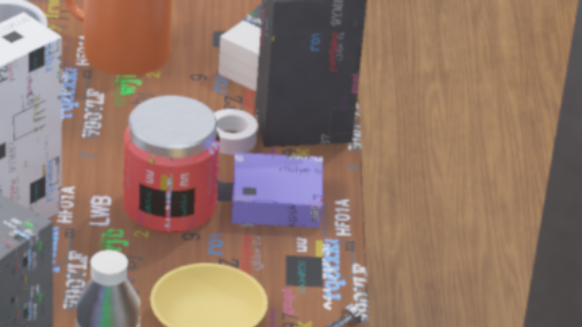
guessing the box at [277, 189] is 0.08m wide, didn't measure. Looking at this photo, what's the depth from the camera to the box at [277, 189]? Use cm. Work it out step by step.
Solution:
True size ≈ 8.2 cm
Opposite edges: (234, 187), (320, 192)
Apparent size = √((320 - 234)² + (192 - 187)²) = 86 px
Focal length ≈ 2330 px
Depth = focal length × true size / apparent size = 2330 × 8.2 / 86 = 222.2 cm
